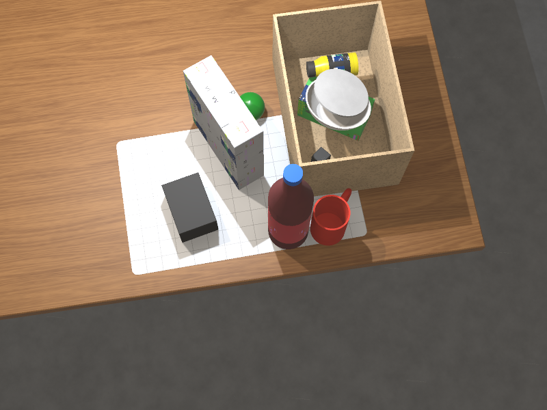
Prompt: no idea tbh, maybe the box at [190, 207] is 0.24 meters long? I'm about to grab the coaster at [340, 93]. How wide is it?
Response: I'd put it at 0.1 meters.

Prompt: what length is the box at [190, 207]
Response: 0.11 meters end to end.

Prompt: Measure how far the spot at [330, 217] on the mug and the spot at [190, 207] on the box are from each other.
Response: Looks like 0.26 meters.

